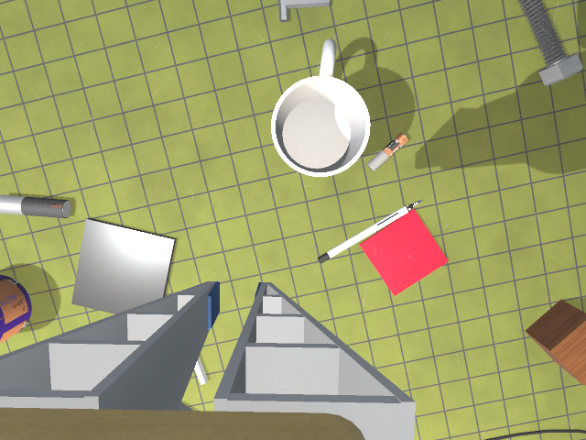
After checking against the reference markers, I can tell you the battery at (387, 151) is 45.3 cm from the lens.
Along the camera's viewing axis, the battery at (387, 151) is 45.3 cm out.
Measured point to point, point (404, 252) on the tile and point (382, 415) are 41.6 cm apart.
